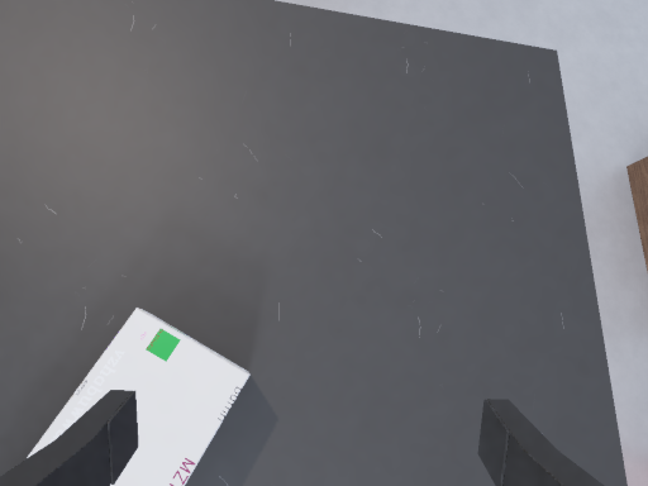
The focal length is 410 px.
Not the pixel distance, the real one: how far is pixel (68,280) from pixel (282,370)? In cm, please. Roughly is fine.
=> 16 cm
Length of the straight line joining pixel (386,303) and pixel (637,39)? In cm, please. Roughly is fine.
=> 181 cm
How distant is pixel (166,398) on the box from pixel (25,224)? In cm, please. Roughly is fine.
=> 16 cm
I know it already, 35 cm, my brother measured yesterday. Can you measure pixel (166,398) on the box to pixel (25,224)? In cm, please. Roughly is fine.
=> 35 cm
